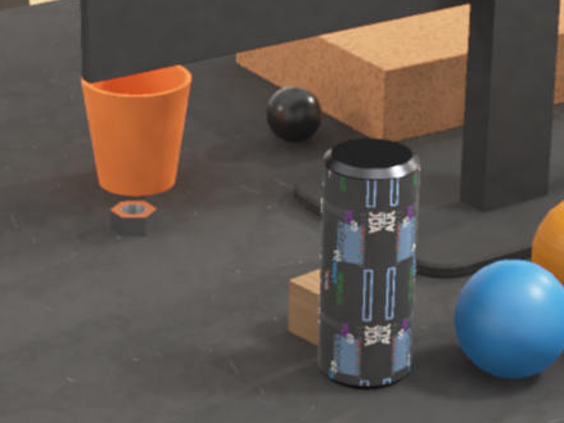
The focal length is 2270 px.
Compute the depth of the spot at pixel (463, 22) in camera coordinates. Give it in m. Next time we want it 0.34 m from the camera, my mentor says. 1.69
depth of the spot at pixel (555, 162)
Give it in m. 1.56
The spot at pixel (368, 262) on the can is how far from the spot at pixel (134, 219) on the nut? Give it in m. 0.26
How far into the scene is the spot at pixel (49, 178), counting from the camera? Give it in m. 1.55
